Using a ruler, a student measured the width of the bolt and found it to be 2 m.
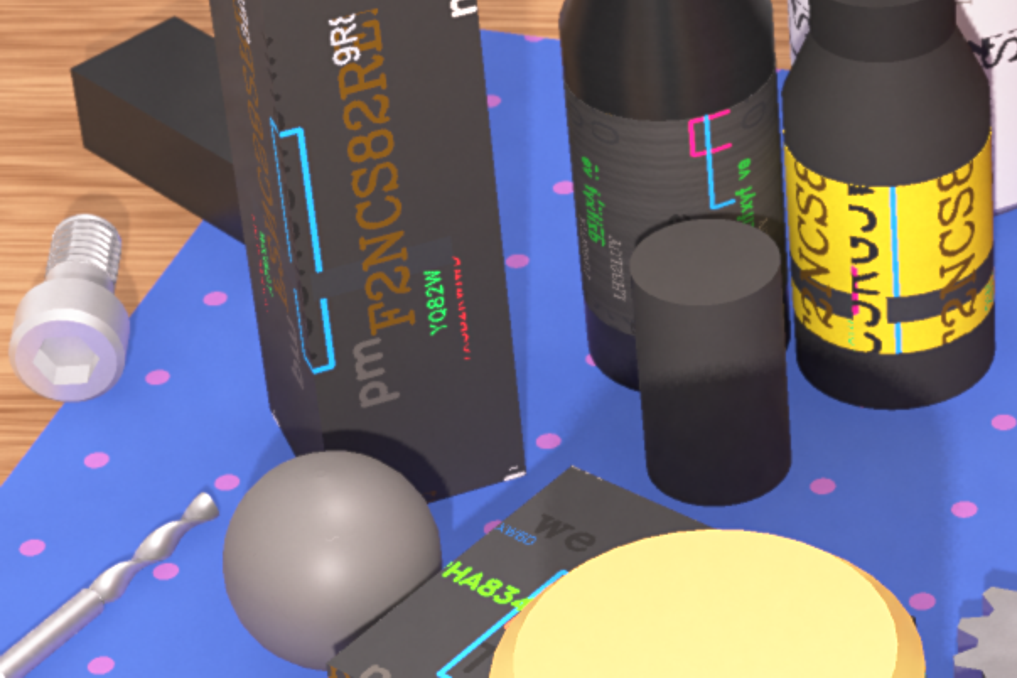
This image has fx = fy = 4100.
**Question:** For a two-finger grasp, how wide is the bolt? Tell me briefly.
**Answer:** Roughly 2 centimeters. The 2 m figure must have the wrong number or unit.

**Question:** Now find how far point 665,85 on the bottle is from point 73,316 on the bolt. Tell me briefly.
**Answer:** Roughly 14 centimeters.

